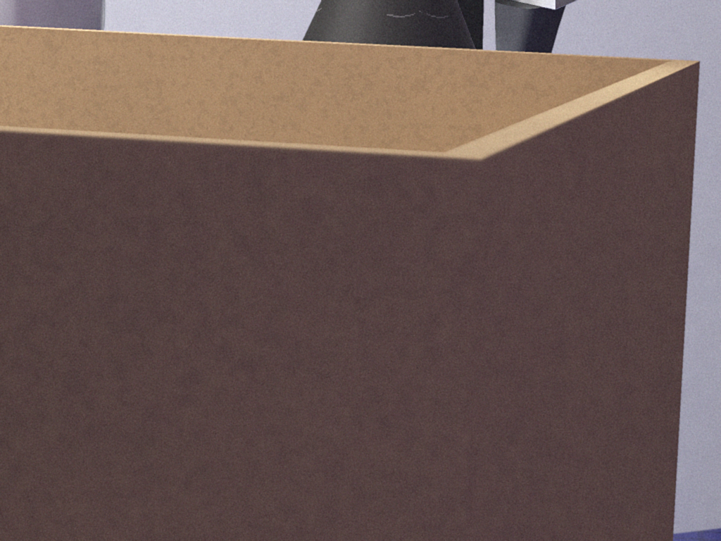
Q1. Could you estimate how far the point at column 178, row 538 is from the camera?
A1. ~391 mm

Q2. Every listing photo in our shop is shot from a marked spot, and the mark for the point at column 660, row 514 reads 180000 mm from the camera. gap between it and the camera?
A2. About 646 mm, going by the photo. Is 180000 mm a typo?

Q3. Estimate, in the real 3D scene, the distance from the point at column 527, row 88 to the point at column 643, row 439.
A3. ~112 mm

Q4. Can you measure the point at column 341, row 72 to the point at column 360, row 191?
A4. ~302 mm

